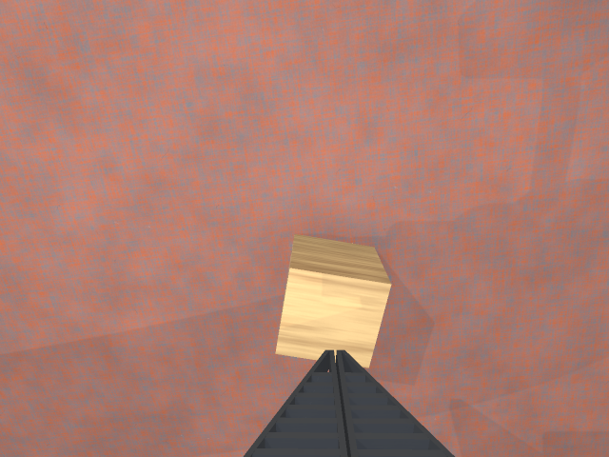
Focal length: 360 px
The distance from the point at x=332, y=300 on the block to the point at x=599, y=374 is 25 cm.
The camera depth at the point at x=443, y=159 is 24 cm.
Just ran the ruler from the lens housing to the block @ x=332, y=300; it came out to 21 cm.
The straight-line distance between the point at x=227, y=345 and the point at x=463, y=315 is 19 cm.
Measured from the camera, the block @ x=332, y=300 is 21 cm away.
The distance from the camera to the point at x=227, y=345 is 29 cm.
